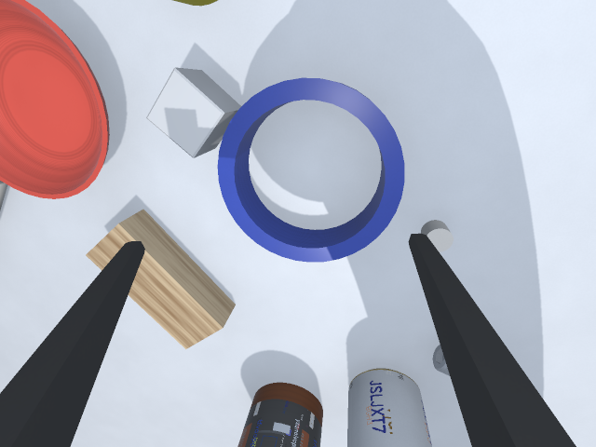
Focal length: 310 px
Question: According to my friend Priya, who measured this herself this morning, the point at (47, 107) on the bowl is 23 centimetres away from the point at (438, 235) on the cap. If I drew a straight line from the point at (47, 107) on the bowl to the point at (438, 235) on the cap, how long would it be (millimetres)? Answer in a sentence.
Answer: It comes to 230 millimetres.

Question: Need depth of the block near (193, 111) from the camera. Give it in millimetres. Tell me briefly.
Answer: Depth: 138 millimetres.

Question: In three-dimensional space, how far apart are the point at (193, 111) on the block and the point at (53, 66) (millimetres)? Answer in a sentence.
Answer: I get 96 millimetres.

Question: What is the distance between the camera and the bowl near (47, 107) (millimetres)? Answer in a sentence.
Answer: The depth is 176 millimetres.

